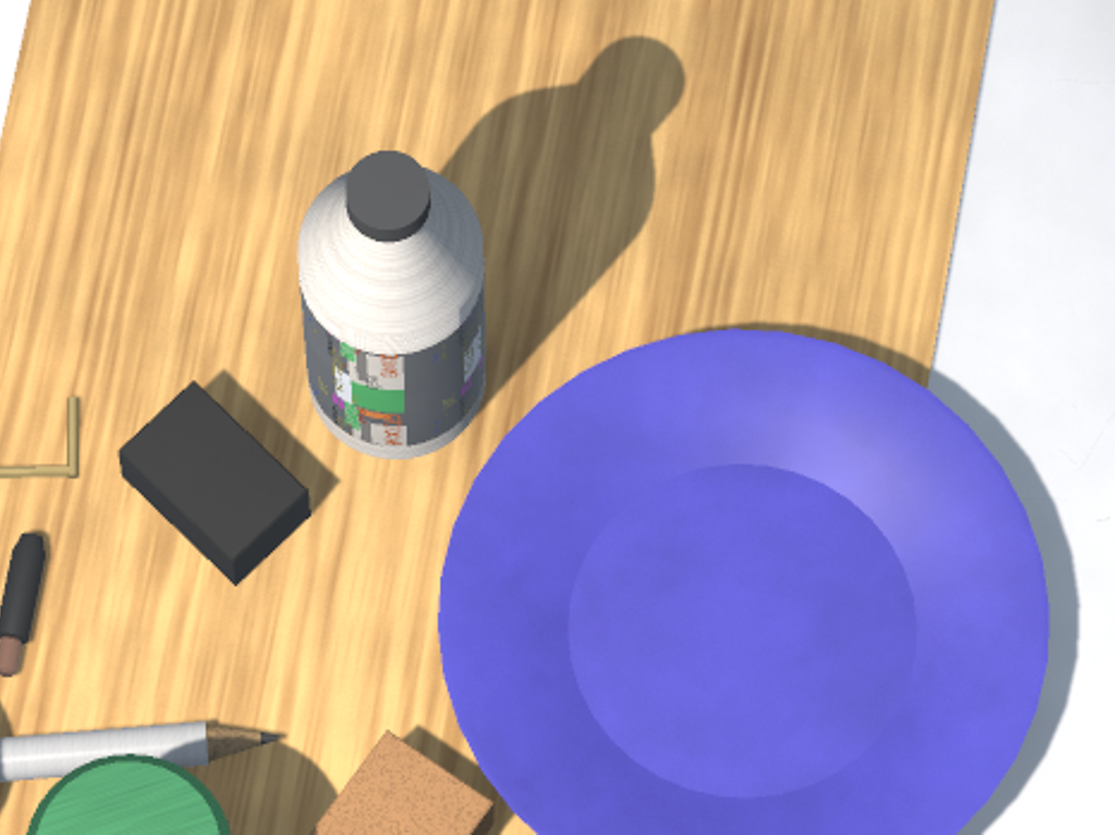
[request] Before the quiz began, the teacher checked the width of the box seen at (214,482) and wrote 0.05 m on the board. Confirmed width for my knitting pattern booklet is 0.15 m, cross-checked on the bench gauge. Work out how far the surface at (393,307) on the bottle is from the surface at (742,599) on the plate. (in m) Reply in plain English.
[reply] 0.24 m
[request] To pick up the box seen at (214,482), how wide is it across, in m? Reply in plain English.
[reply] Using the given value, 0.05 m.
